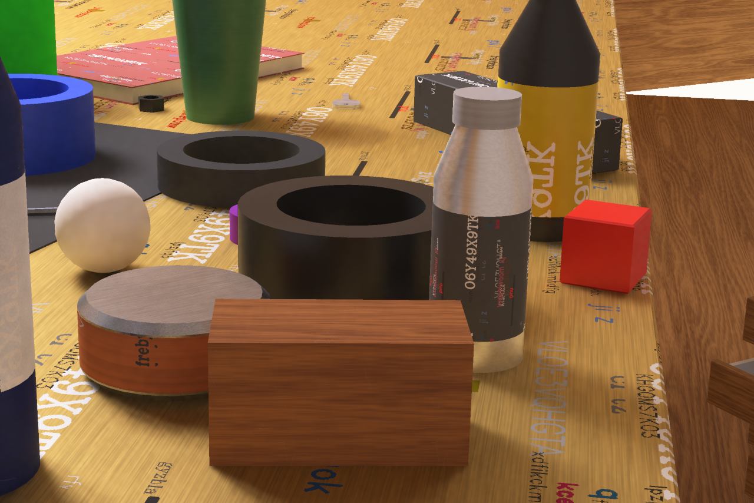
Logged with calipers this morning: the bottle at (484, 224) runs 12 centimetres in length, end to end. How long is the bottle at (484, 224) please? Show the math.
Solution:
Physical size ≈ 12.0 cm (as stated)
There's nothing to calculate: the length is 12.0 cm.
